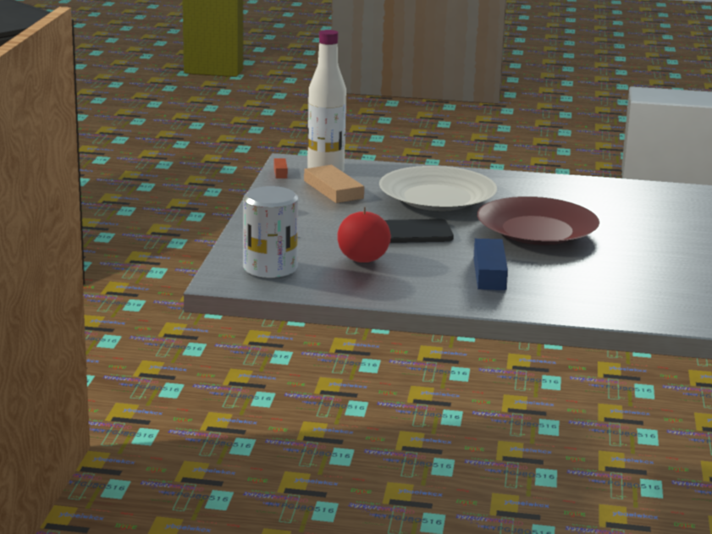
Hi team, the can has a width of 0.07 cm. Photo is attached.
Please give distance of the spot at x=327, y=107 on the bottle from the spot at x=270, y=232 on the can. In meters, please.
0.43 m.

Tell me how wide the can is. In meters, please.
That 0.07 cm doesn't fit this picture. I'd estimate 0.07 m.

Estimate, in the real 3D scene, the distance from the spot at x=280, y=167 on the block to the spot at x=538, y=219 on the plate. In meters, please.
0.43 m.

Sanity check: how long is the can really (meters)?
0.13 m.

